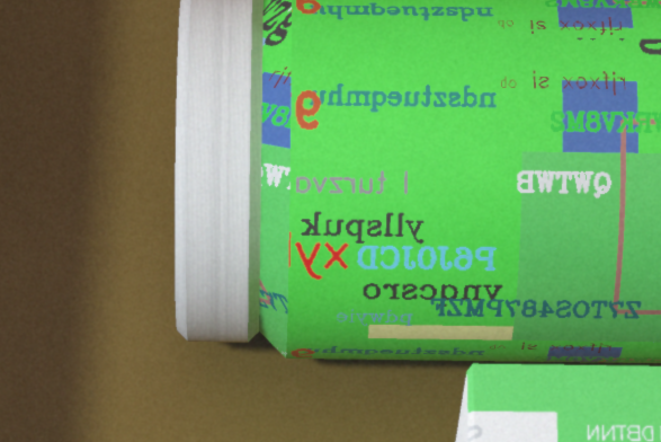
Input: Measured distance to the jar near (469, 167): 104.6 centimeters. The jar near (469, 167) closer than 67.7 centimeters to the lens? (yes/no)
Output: No.
